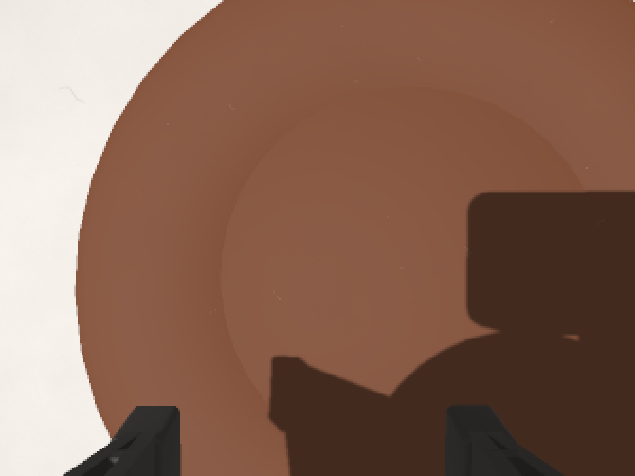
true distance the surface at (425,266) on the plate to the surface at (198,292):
0.08 m
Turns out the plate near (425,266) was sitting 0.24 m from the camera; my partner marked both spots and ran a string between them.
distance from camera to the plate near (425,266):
0.24 m
